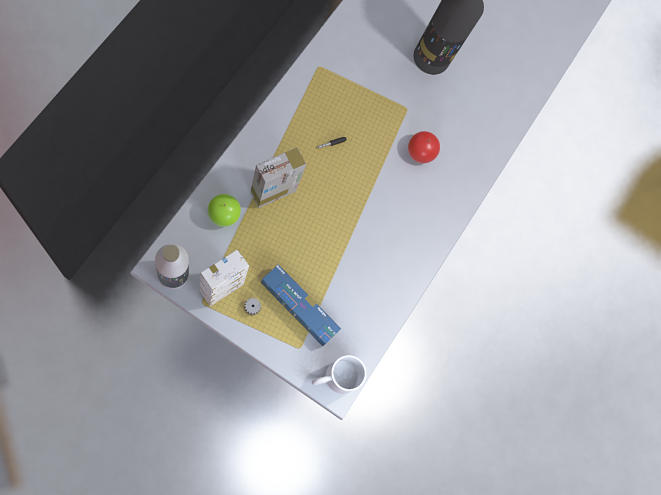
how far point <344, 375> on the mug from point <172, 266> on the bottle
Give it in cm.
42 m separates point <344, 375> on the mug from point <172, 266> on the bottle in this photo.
42 m can't be right. It looks like about 42 cm.
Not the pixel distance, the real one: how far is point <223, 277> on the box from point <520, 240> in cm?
Estimated: 150 cm.
